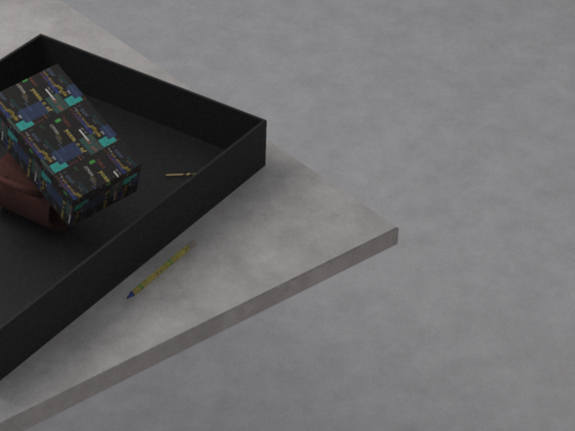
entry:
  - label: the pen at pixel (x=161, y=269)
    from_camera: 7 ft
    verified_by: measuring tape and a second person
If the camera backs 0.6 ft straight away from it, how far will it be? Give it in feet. 7.6
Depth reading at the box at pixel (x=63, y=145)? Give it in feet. 7
